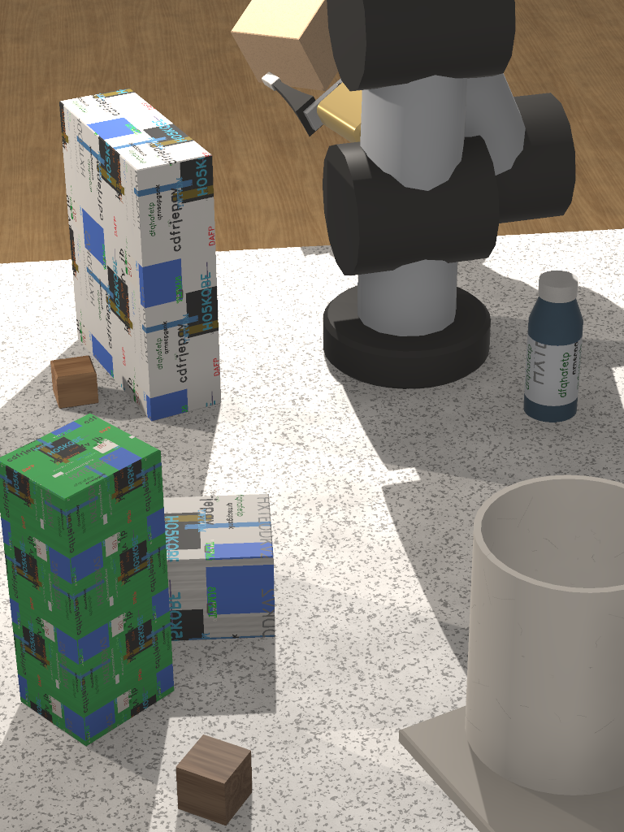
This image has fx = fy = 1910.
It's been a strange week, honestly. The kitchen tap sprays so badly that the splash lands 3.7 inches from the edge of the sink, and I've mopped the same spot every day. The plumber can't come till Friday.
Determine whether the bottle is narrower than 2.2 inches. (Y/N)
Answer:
Y.
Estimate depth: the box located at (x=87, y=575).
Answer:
44 inches.
